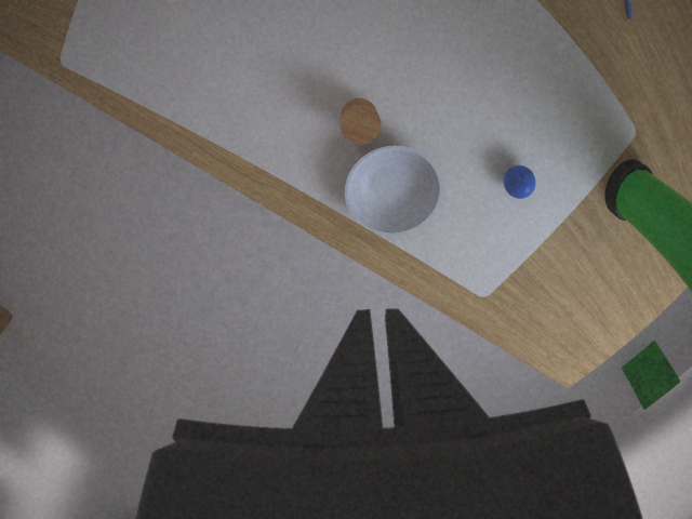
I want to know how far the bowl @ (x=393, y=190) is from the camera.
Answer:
approximately 387 mm
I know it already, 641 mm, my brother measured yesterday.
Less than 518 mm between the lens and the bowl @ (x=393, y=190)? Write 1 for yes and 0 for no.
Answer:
0
